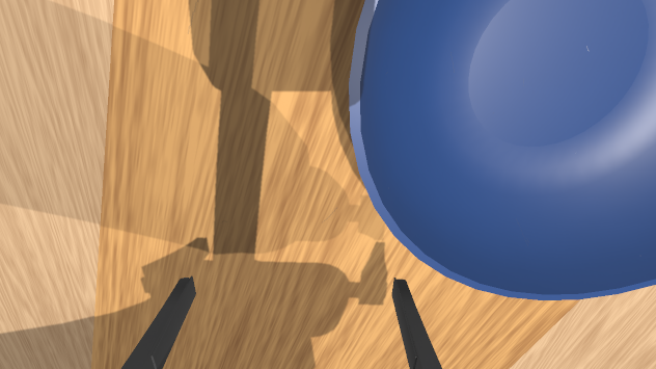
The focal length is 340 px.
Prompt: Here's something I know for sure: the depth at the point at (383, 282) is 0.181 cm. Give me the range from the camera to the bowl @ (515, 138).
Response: ~0.136 metres.

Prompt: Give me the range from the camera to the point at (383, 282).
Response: That 0.181 cm doesn't fit this picture. I'd estimate 0.181 metres.

